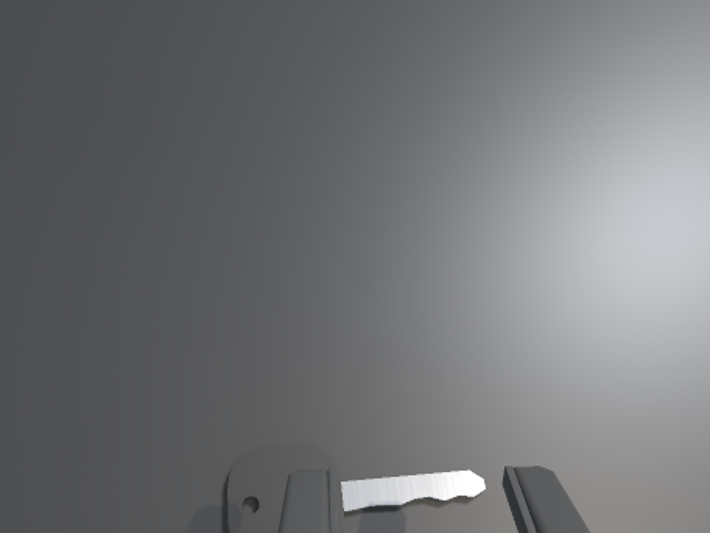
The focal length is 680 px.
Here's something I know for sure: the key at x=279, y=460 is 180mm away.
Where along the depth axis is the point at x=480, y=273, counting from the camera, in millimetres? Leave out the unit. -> 210
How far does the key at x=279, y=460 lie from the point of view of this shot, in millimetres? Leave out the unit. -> 180
